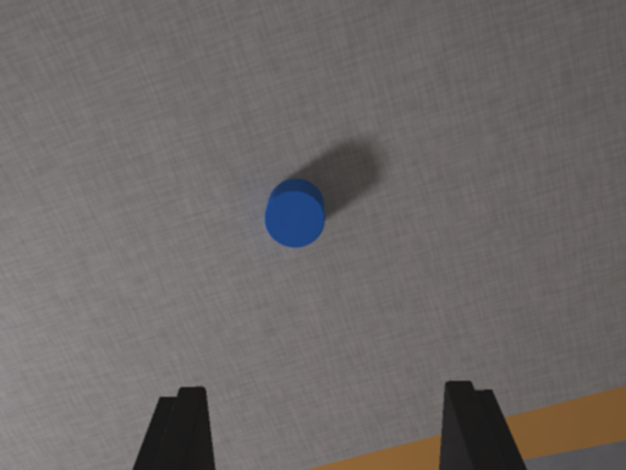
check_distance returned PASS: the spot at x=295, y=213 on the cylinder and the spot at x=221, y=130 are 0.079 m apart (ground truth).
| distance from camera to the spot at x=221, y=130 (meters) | 0.417 |
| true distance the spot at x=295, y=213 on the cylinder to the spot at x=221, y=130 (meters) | 0.079 |
